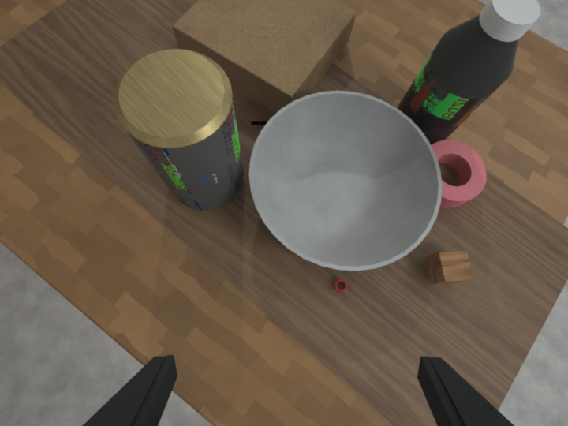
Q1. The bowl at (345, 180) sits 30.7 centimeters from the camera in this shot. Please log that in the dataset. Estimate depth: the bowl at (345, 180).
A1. The stated value is 30.7 centimeters.

